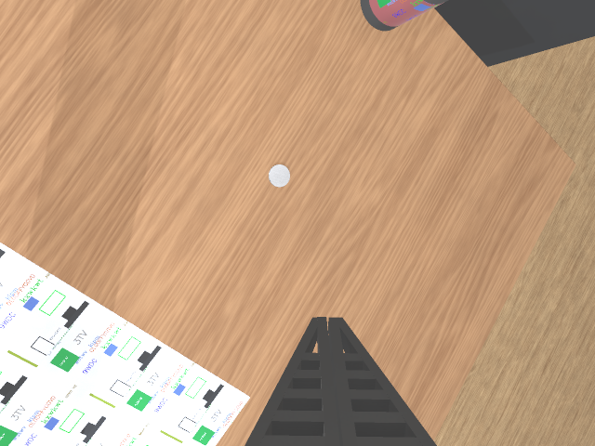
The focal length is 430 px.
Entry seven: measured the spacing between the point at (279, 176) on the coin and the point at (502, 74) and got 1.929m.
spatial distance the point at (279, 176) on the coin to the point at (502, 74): 1.929m
